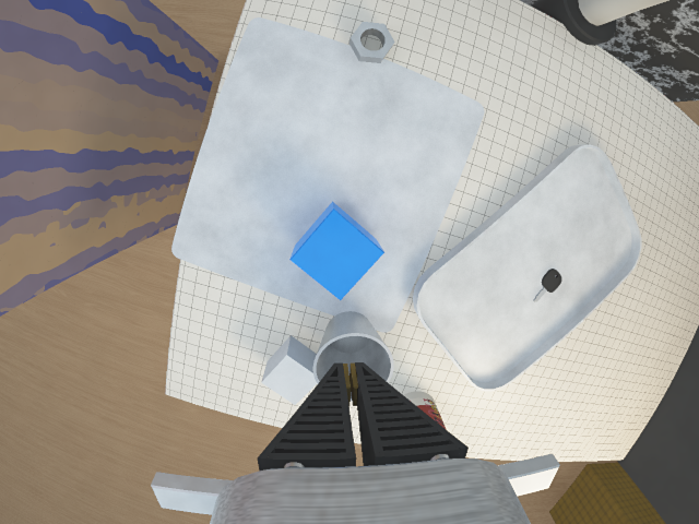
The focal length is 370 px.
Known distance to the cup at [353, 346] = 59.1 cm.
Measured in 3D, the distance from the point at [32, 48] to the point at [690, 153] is 138.9 cm.
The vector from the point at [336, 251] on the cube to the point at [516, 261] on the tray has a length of 30.8 cm.
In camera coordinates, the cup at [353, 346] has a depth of 59.1 cm.
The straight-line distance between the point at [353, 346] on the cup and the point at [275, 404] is 18.2 cm.
